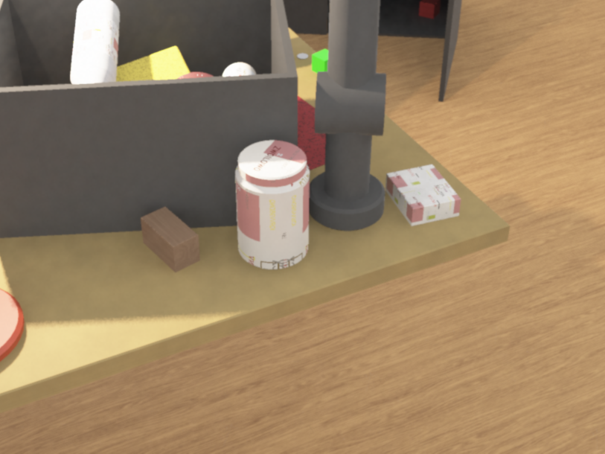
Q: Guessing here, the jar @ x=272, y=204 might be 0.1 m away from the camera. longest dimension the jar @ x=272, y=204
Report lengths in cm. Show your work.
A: Distance ≈ 118.2 cm
Edges: (272, 141), (272, 269)
Apparent size = 269 − 141 = 128 px
Focal length ≈ 970 px
True size = distance × apparent size ÷ focal length = 118.2 × 128 ÷ 970 = 15.6 cm
